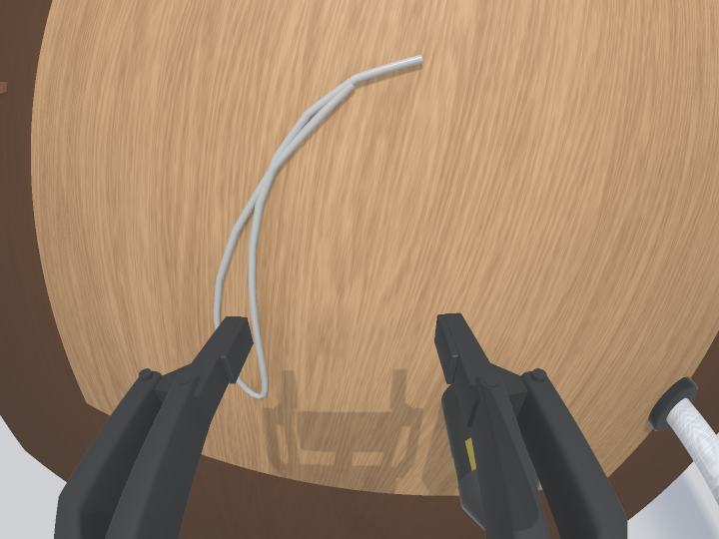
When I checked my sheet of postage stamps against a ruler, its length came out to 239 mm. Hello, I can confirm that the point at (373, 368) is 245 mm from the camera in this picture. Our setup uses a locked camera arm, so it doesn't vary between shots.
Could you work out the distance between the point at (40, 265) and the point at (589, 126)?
I get 1931 mm.

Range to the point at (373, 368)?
The stated value is 245 mm.

